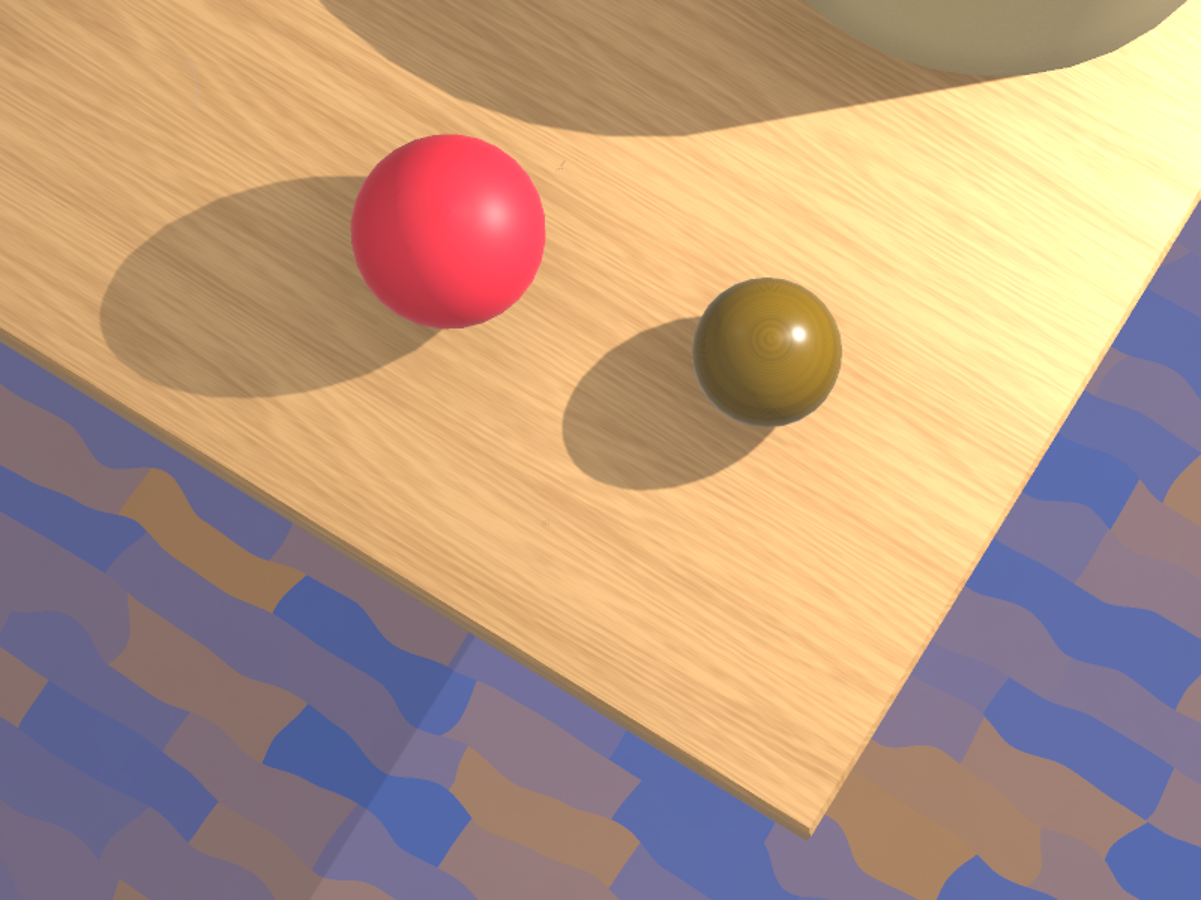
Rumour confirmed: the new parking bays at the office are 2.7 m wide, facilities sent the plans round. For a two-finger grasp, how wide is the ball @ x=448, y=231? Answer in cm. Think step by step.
Distance ≈ 139.3 cm
Opposite edges: (352, 231), (544, 231)
Apparent span = 544 − 352 = 192 px
Focal length ≈ 4120 px
True span = distance × apparent span / focal length = 139.3 × 192 / 4120 = 6.5 cm
